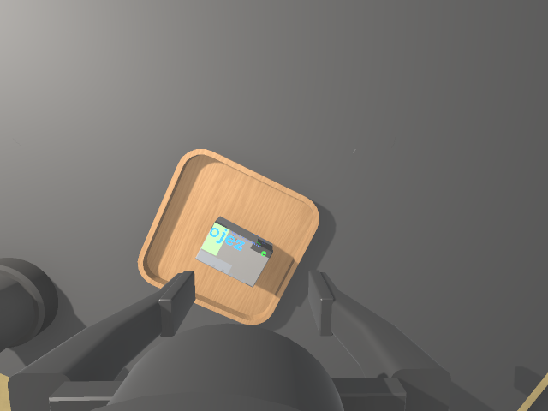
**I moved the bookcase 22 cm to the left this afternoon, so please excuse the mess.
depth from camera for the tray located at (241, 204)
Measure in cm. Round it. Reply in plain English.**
Relative to the camera, the tray located at (241, 204) sits at a depth of 26 cm.

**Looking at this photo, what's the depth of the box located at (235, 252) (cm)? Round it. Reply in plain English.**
Seen from the camera, the box located at (235, 252) lies at a depth of 23 cm.

